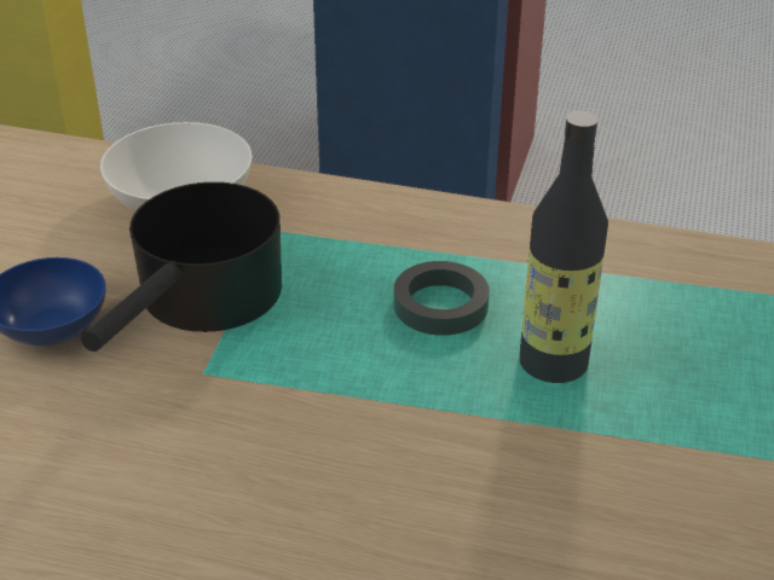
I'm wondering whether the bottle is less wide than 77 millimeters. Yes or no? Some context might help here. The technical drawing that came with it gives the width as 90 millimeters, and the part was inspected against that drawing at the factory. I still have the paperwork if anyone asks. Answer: no
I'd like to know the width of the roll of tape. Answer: The roll of tape measures 132 millimeters across.
